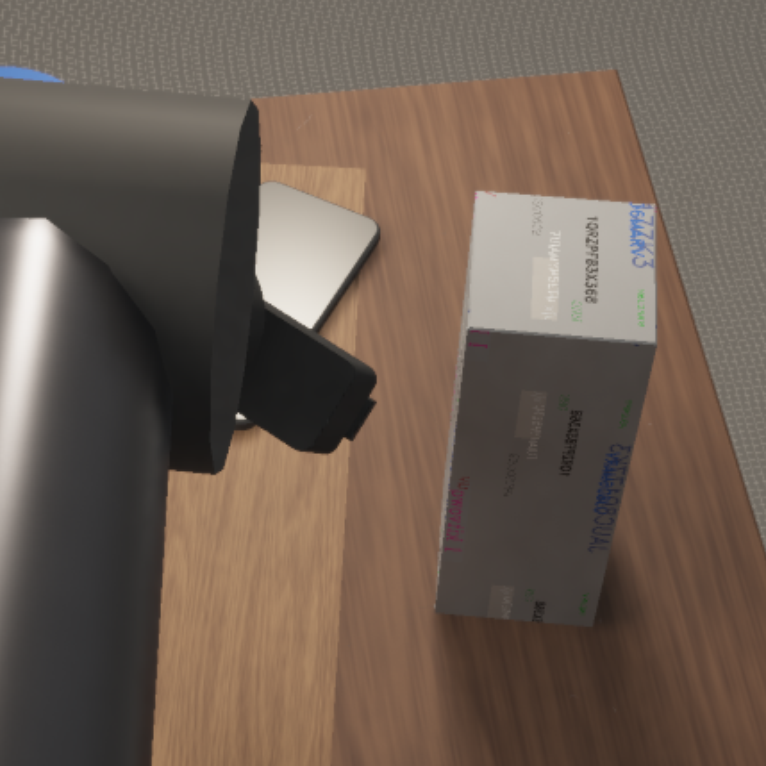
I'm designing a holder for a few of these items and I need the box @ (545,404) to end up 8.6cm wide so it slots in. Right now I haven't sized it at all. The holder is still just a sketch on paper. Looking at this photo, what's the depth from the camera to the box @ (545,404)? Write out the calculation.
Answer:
Real size ~ 7.2 cm
Opposite edges: (454, 398), (640, 419)
Size in the image = sqrt((640 - 454)**2 + (419 - 398)**2) = 187 px
Focal length ~ 2100 px
Depth = focal length * real size / size in the image = 2100 * 7.2 / 187 = 80.9 cm
